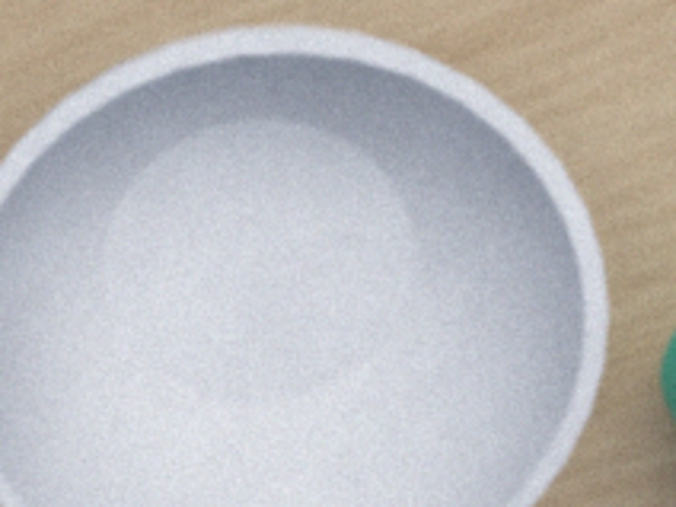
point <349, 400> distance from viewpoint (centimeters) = 25.6
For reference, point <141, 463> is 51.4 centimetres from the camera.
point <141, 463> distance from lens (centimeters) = 51.4
